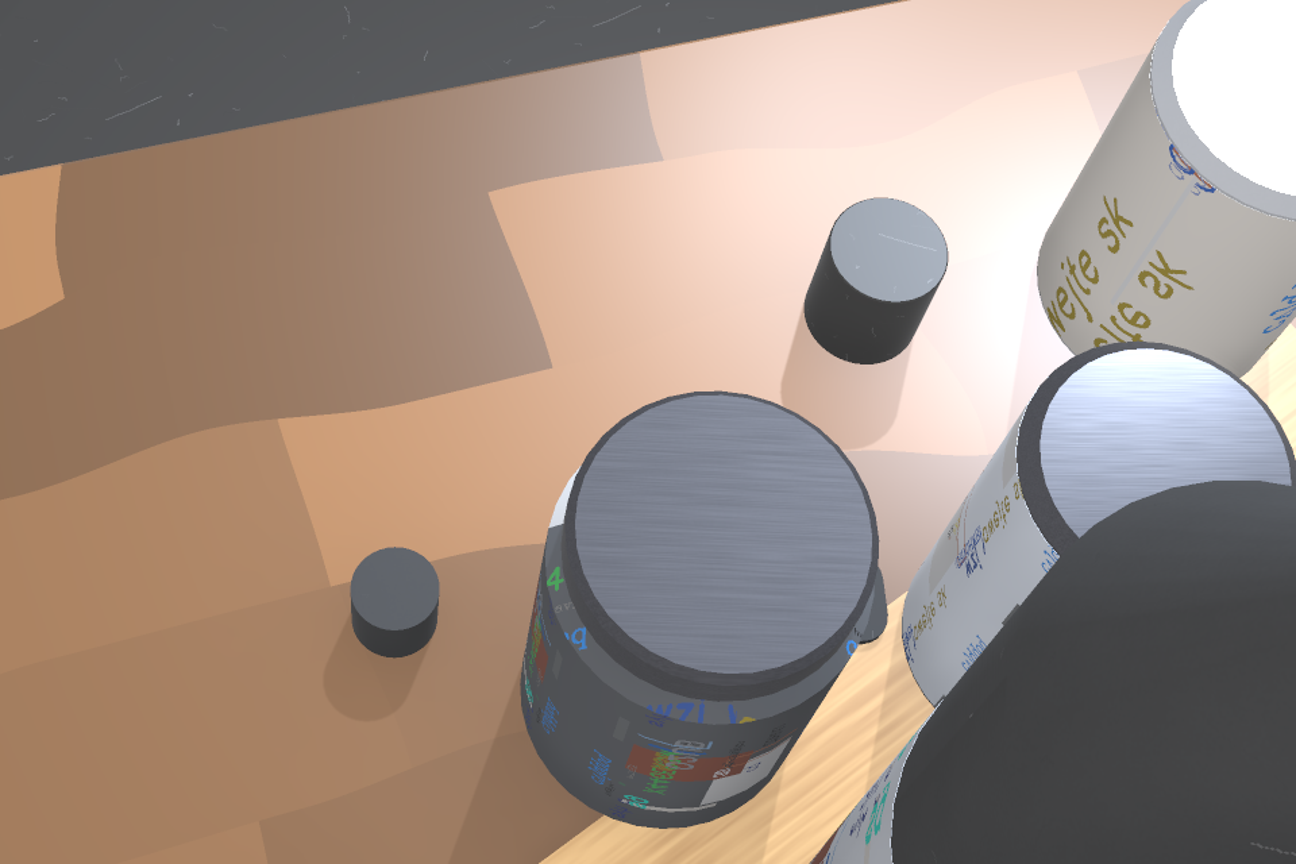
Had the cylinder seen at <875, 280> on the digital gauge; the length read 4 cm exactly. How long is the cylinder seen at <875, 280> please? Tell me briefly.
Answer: According to the information above, 4 cm.
